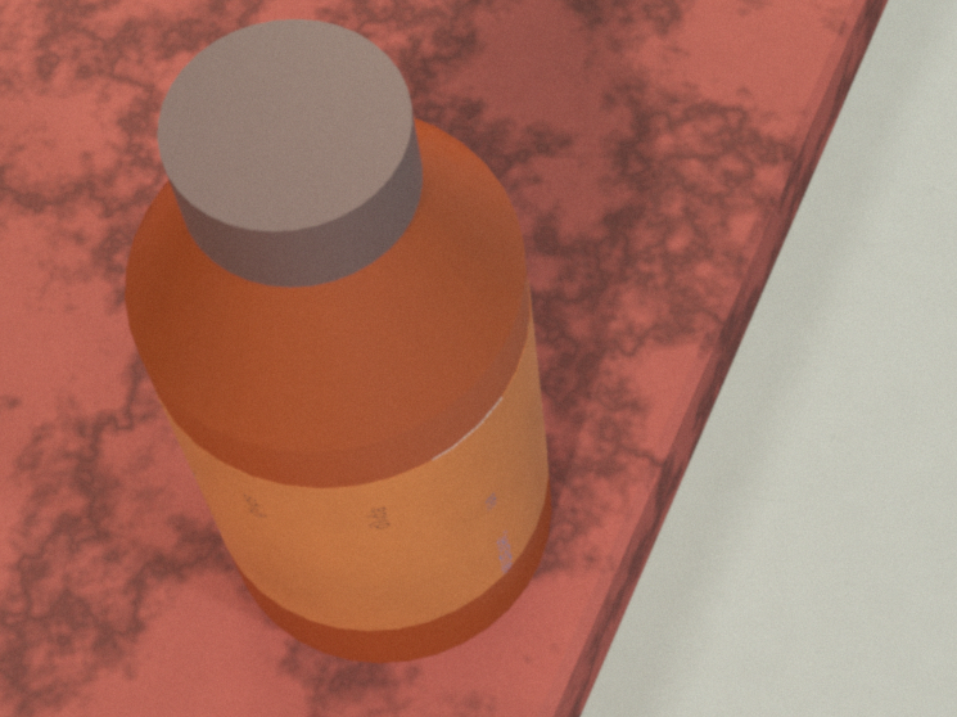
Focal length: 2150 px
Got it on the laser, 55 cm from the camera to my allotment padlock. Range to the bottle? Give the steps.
Real size ≈ 5.1 cm
Endpoints: (168, 420), (524, 256)
Size in pixels = sqrt((524 - 168)^2 + (420 - 256)^2) = 392 px
Depth = focal length * real size / size in pixels = 2150 * 5.1 / 392 = 28.0 cm
